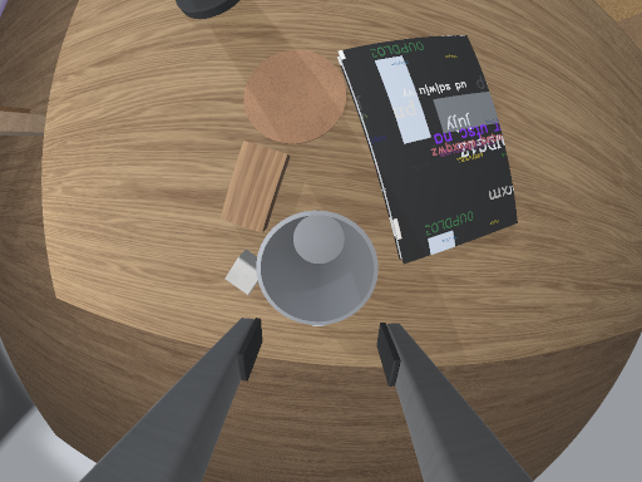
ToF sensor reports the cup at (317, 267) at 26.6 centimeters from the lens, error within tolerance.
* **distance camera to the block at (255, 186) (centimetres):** 23.7
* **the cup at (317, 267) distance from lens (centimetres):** 26.6
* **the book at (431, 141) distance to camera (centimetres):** 23.2
